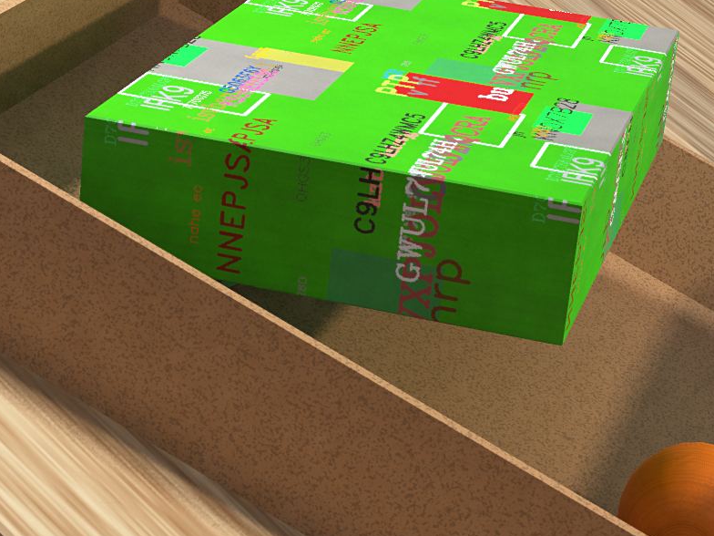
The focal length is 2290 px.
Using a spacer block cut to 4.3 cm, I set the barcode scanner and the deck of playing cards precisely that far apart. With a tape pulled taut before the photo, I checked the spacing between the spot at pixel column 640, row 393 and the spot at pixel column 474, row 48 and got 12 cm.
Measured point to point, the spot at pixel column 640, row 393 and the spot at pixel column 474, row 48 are 12 cm apart.
